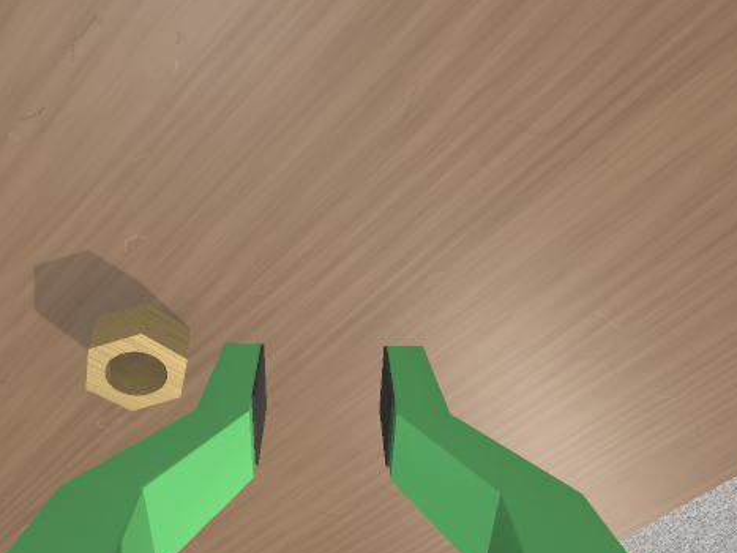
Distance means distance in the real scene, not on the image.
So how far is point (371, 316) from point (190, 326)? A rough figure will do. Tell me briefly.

Around 8 cm.

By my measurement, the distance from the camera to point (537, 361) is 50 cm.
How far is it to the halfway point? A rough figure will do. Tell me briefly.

That would be 25 cm.

